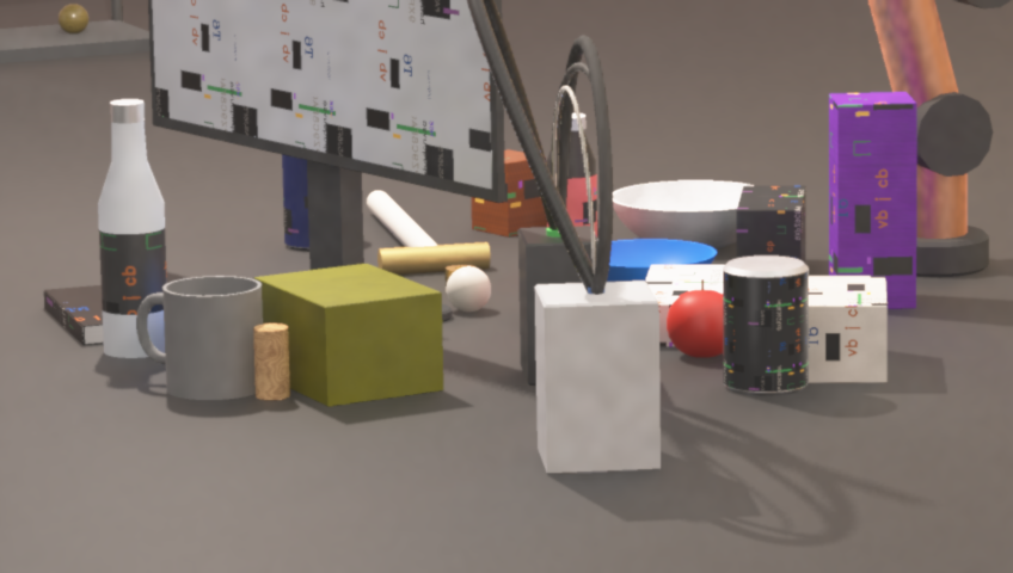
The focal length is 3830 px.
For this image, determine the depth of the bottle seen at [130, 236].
347 cm.

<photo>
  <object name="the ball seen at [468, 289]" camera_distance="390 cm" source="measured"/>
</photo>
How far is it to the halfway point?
195 cm.

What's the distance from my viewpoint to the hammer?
415 cm.

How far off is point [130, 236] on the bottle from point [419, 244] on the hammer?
51 cm.

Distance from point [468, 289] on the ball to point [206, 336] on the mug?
42 cm.

